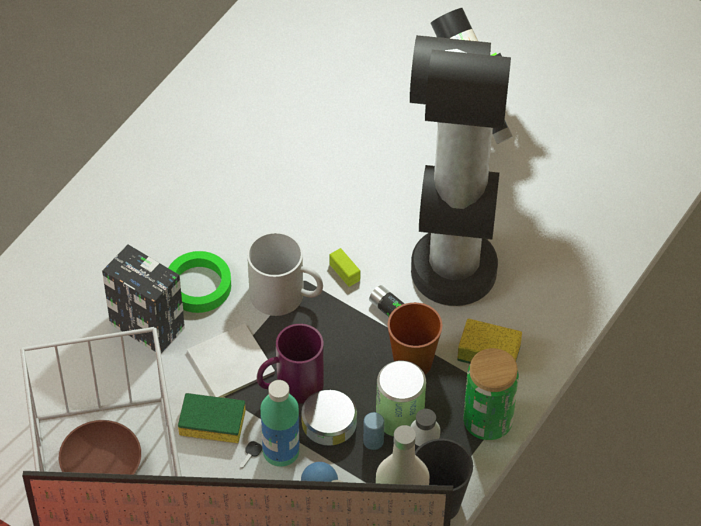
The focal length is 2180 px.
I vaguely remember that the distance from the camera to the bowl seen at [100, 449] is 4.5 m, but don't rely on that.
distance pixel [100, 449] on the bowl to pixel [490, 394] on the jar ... 0.6 m
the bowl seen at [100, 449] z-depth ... 3.3 m
